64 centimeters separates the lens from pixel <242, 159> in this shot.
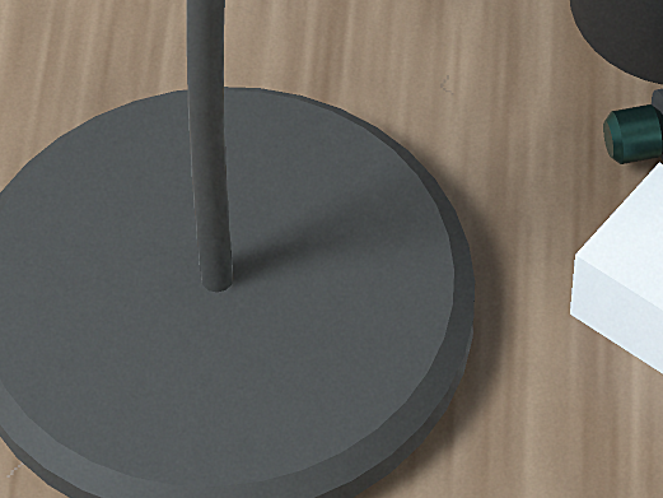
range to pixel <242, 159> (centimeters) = 64
